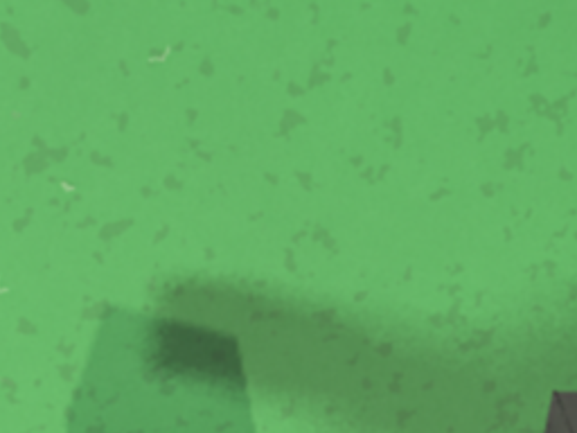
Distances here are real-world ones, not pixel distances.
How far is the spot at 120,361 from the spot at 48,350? That's roughly 14 mm.
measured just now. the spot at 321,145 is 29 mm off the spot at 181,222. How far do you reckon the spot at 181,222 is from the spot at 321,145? 29 mm, going by the figure you gave.
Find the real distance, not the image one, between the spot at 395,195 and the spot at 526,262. It comes to 33 mm.
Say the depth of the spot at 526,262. That's 202 mm.
